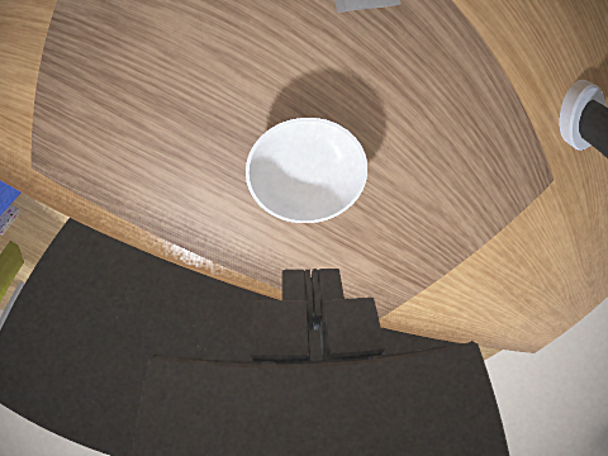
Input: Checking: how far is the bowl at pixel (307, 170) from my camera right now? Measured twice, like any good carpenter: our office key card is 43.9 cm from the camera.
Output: 24.7 cm
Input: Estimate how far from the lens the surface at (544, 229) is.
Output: 32.5 cm
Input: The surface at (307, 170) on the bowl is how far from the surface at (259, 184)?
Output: 4.6 cm
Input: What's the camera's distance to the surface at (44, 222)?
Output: 119.4 cm
